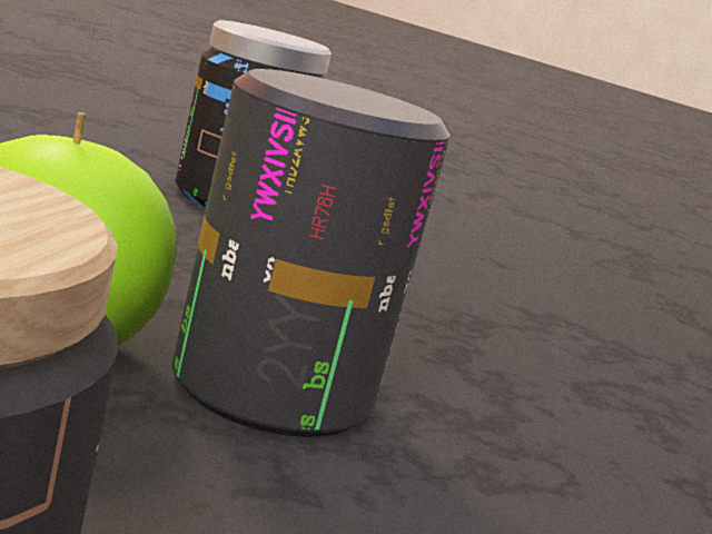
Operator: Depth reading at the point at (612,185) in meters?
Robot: 1.092m or so.
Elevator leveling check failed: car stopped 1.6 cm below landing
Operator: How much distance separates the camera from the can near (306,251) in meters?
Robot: The camera is 0.331m from the can near (306,251).
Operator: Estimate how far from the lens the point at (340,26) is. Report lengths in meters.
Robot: 2.384m.
